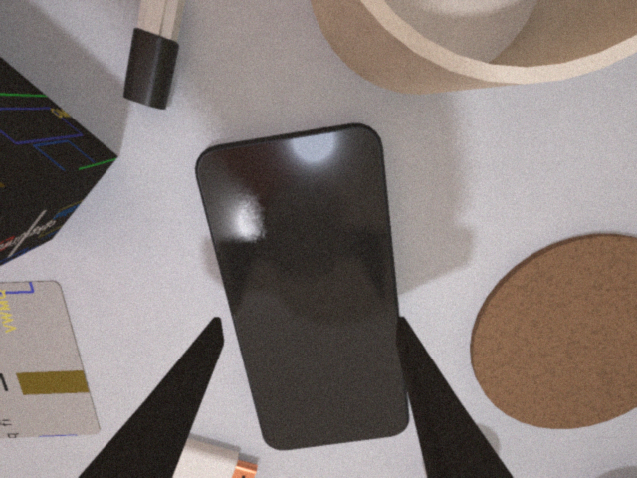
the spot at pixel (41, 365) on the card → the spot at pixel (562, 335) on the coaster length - 24.5cm.
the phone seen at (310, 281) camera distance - 16.5cm.
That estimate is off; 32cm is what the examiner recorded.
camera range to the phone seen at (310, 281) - 32cm.
